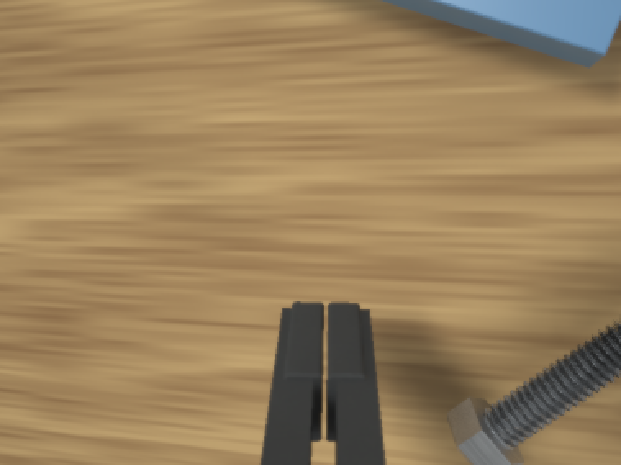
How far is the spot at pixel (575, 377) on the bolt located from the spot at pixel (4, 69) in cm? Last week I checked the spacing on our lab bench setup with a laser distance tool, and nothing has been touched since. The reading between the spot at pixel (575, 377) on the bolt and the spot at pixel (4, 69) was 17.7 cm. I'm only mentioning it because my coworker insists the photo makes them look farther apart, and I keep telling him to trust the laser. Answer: 17.7 cm
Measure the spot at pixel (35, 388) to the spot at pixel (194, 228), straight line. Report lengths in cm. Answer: I get 7.9 cm.
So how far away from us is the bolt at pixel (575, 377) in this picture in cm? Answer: 13.5 cm from the camera.
